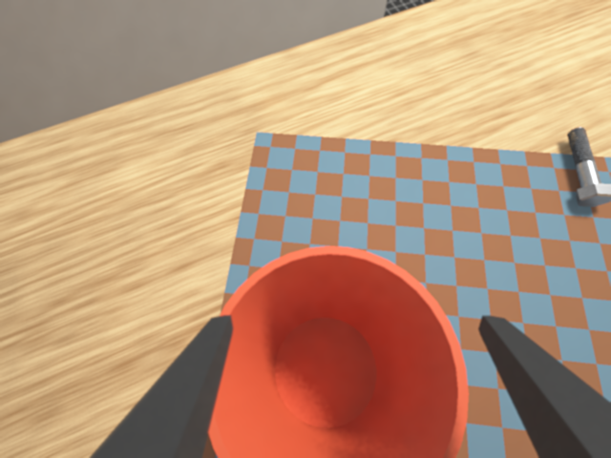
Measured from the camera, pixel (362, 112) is 9.5 inches away.
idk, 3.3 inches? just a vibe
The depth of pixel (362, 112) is 9.5 inches.
